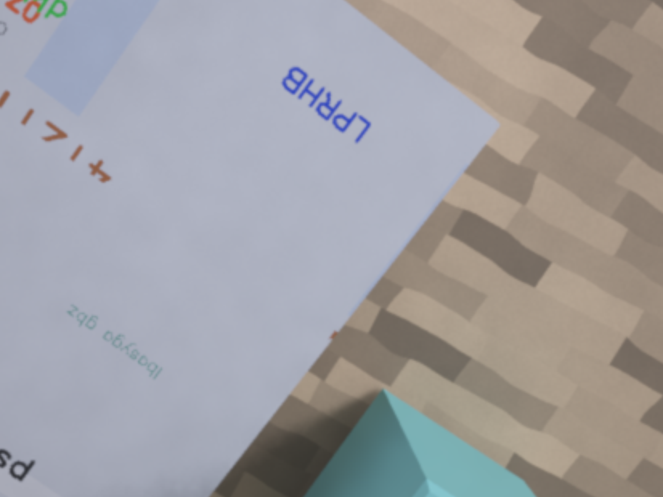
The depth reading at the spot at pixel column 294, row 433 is 210 mm.
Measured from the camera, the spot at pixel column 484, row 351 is 211 mm away.
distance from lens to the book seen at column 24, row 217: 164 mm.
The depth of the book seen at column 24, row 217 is 164 mm.
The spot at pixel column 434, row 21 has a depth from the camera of 198 mm.
